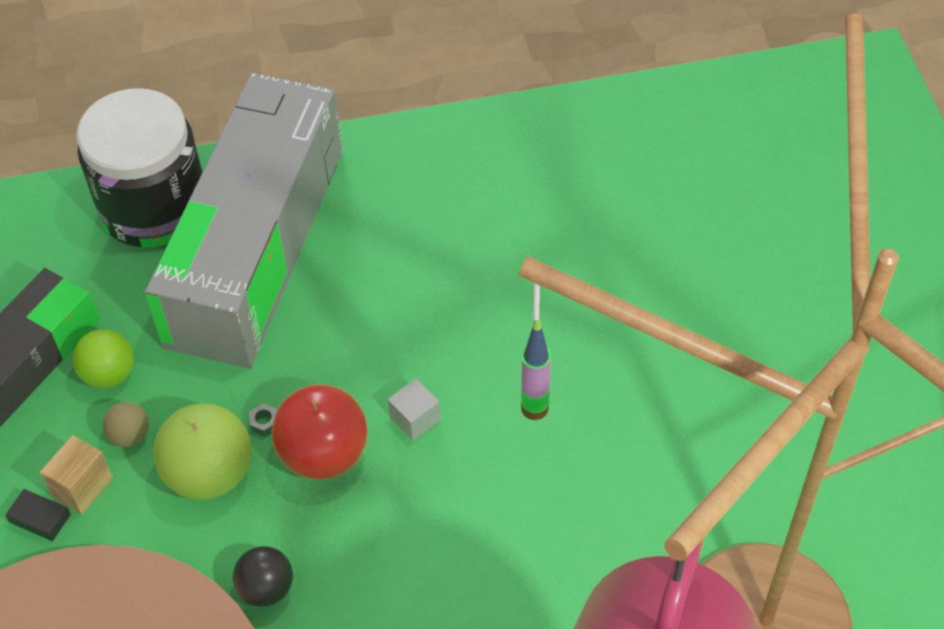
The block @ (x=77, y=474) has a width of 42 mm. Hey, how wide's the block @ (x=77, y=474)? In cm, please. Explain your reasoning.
Actual size ≈ 4.2 cm (given)
Answer: 4.2 cm
